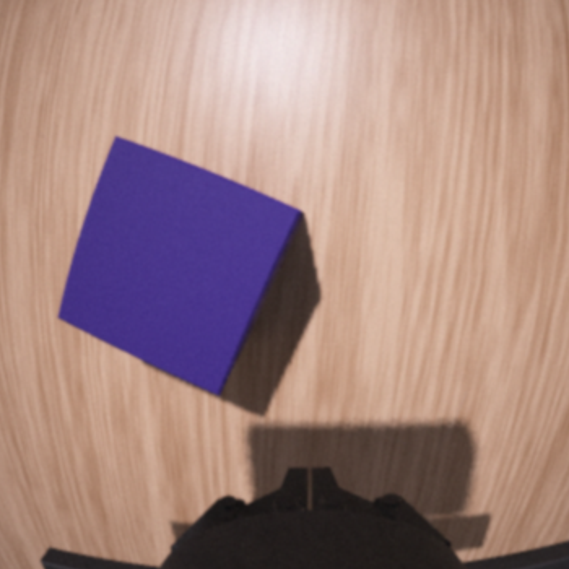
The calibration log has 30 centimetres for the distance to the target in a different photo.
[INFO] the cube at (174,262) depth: 8 centimetres.
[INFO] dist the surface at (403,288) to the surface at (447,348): 2.6 centimetres.
